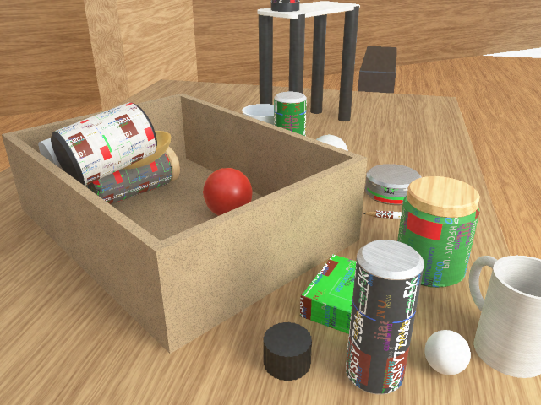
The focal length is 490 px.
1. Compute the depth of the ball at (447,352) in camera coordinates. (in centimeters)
Roughly 43.4 centimeters.
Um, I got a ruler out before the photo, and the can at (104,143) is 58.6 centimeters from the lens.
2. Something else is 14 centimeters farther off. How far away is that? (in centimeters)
72.6 centimeters.
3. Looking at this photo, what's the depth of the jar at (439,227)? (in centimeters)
Roughly 52.5 centimeters.
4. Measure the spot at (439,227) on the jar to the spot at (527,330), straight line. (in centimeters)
Roughly 13.7 centimeters.
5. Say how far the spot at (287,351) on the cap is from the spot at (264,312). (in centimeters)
Roughly 9.5 centimeters.
